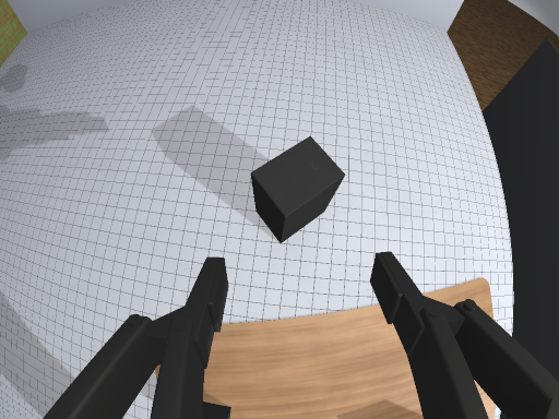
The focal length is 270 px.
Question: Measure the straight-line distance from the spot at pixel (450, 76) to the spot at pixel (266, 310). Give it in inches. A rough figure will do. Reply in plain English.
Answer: Somewhere around 20in.

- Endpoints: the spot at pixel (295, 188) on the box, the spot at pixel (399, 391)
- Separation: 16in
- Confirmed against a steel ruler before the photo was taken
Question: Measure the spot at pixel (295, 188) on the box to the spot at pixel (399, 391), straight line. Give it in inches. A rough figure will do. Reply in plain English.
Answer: It's 16in, as stated.

